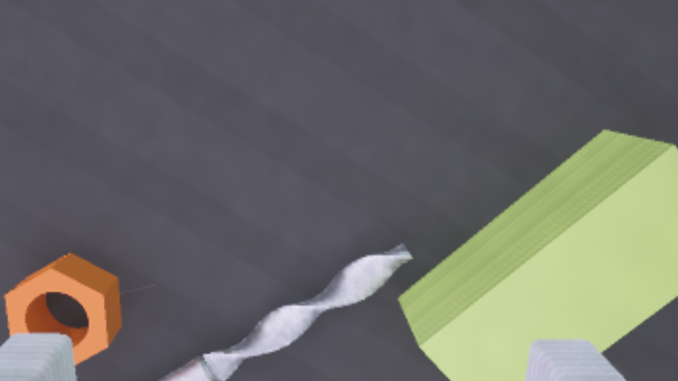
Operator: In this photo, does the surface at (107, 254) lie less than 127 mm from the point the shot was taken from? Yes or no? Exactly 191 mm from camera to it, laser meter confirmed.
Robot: no
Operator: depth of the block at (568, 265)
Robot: 165 mm
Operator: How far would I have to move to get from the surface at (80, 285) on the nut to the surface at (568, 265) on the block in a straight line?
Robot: 142 mm
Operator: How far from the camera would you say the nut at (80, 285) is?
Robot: 176 mm
